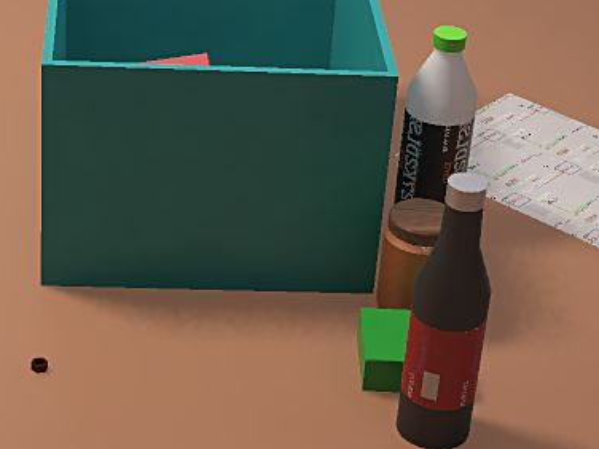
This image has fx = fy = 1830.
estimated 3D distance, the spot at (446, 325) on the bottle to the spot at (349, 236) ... 0.24 m
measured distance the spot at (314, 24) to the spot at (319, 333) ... 0.47 m
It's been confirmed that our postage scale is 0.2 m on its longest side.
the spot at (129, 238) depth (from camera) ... 1.61 m
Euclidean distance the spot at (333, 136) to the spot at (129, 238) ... 0.2 m
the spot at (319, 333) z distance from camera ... 1.6 m
